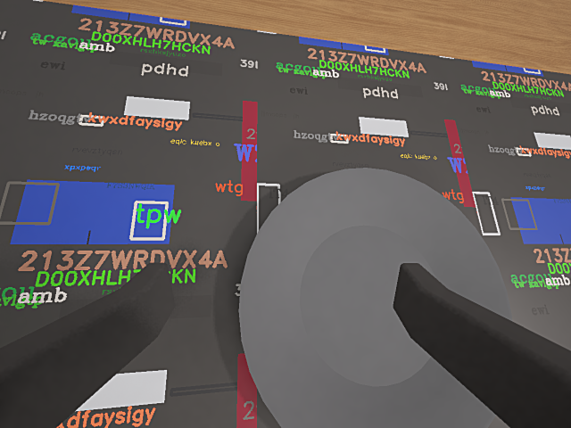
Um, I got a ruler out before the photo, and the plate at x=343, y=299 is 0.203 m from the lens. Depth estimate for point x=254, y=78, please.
0.252 m.

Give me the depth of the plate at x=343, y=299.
0.203 m.

